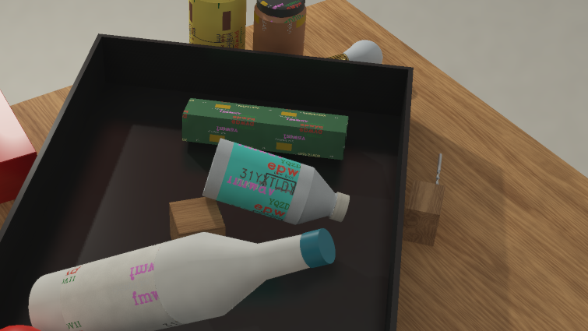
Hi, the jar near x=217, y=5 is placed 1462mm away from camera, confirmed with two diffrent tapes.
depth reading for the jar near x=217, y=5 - 1462mm
